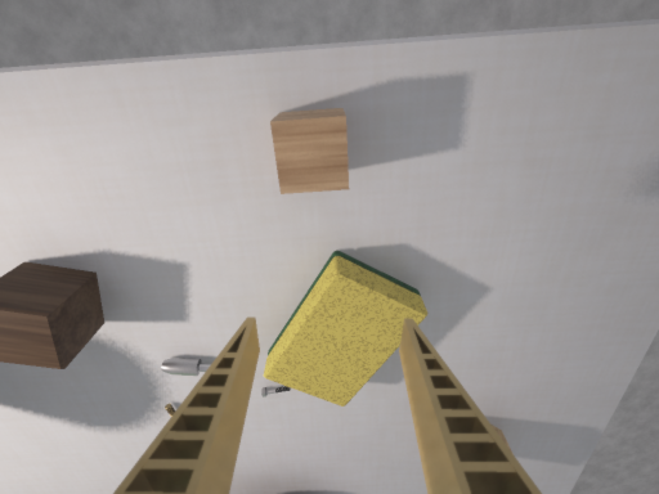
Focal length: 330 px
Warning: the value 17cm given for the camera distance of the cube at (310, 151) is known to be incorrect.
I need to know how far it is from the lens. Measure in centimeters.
14cm
